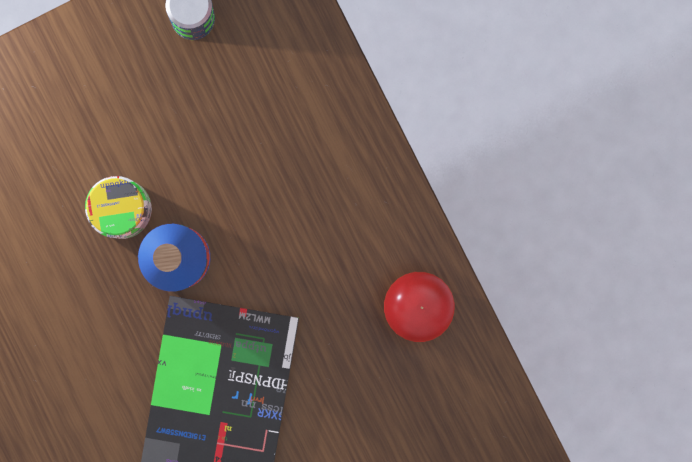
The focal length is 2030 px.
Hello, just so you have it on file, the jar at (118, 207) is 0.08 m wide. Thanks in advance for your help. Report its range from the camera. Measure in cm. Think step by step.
Real size = 8.0 cm (your figure)
Opposite edges: (85, 207), (151, 207)
Size in pixels = 151 - 85 = 66 px
Depth = focal length * real size / size in pixels = 2030 * 8.0 / 66 = 246.1 cm
